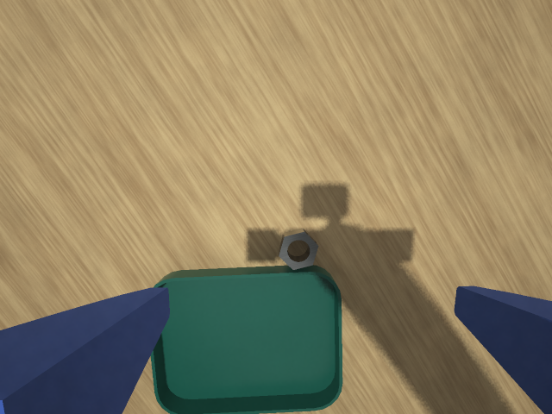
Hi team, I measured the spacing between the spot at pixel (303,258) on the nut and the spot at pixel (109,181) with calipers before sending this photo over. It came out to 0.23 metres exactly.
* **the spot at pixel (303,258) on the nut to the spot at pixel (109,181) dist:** 0.23 metres
